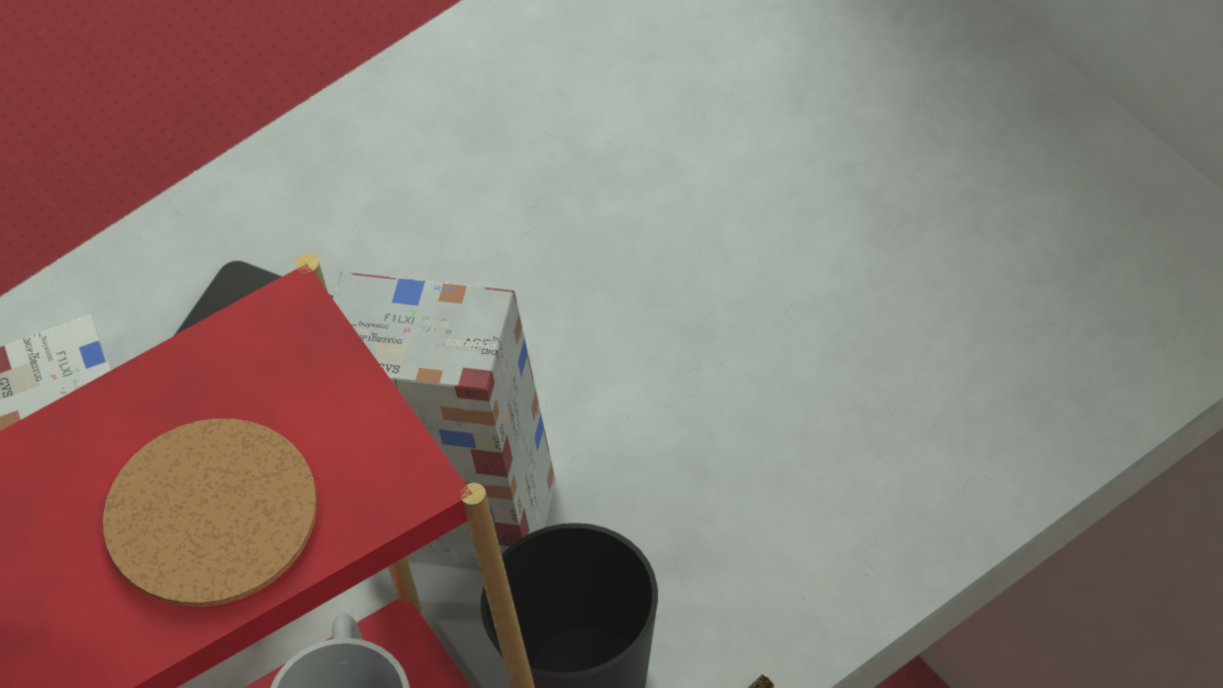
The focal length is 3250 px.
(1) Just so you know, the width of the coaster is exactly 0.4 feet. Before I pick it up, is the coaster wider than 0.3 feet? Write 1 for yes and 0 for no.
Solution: 1
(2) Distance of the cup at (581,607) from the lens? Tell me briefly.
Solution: That's 7.3 feet.
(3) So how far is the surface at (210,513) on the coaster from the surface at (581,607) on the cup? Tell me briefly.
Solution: I get 1.5 feet.
